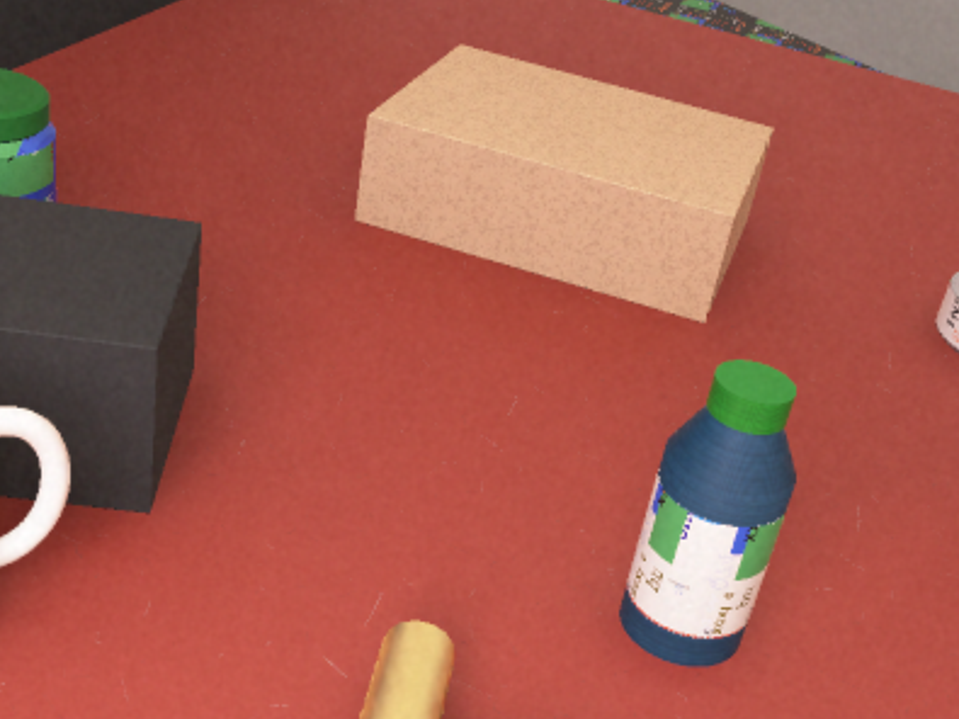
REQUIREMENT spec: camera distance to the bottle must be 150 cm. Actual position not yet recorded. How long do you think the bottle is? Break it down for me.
Depth ≈ 51.8 cm
Edge pixels: (665, 658), (763, 365)
Size in pixels = √((763 − 665)² + (658 − 365)²) = 309 px
Focal length ≈ 1380 px
Actual size = depth × size in pixels / focal length = 51.8 × 309 / 1380 = 11.6 cm
